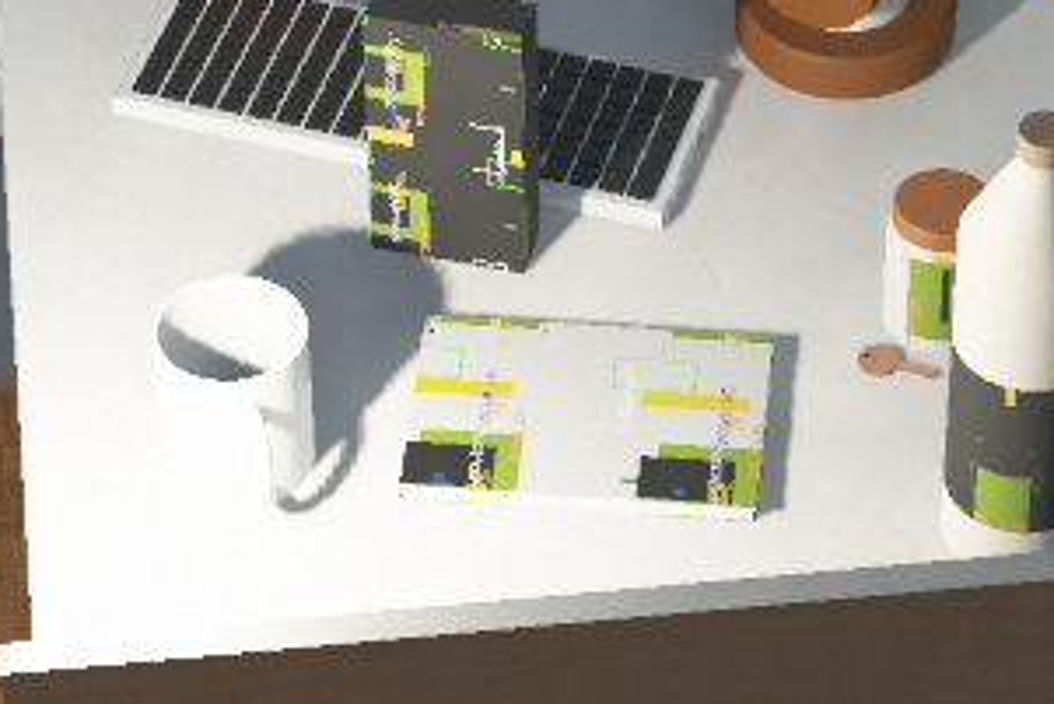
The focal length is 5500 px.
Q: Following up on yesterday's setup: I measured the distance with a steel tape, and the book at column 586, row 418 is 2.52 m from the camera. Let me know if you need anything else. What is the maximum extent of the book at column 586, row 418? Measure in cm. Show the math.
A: Distance from the camera = 252.0 cm (as stated)
Endpoints: (411, 407), (764, 429)
Size in the image = √((764 − 411)² + (429 − 407)²) = 354 px
Actual size = distance from the camera × size in the image ÷ focal length = 252.0 × 354 ÷ 5500 = 16.2 cm
